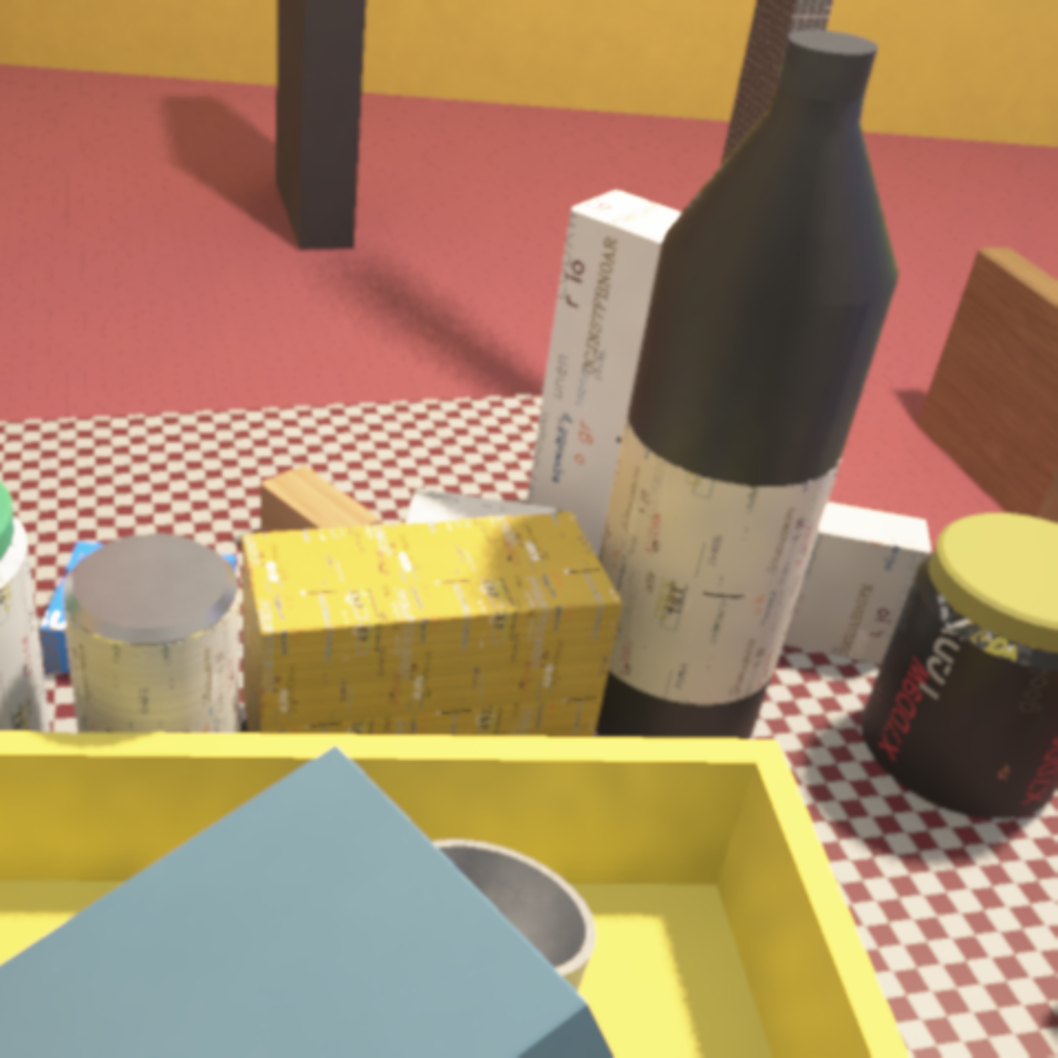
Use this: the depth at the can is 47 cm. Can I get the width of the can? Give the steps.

Depth ≈ 47.0 cm (as stated)
Edge pixels: (67, 633), (236, 633)
Apparent span = 236 − 67 = 169 px
Focal length ≈ 1270 px
Physical span = depth × apparent span ÷ focal length = 47.0 × 169 ÷ 1270 = 6.3 cm
